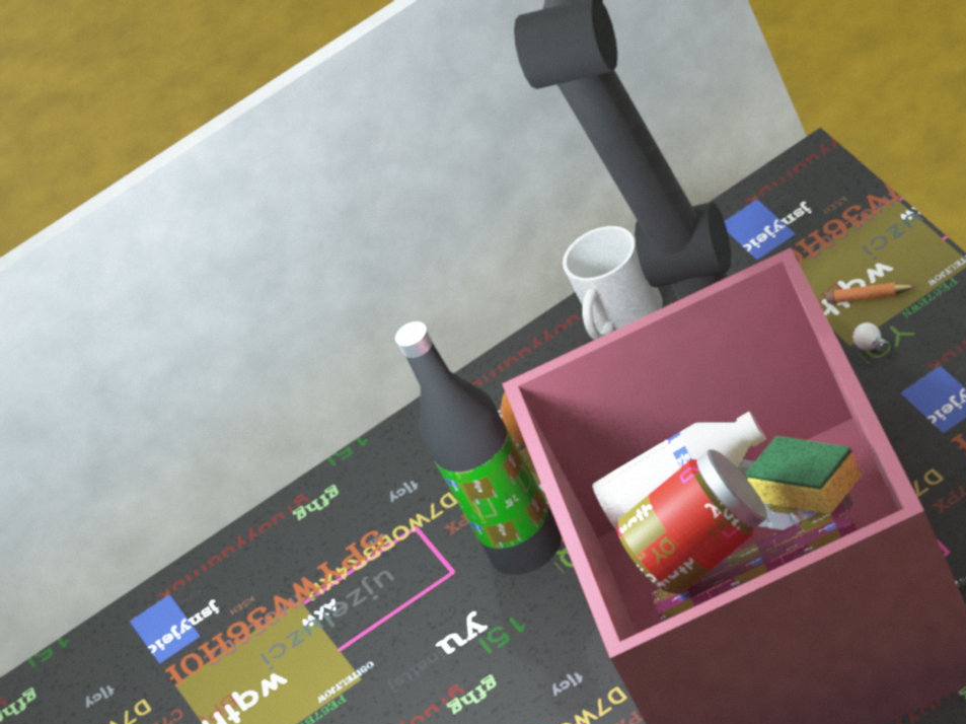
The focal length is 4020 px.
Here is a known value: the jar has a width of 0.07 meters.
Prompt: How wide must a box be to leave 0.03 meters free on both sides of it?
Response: Going by the figure you gave, it's 0.13 meters.

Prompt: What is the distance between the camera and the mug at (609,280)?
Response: The camera is separated from the mug at (609,280) by 3.26 meters.

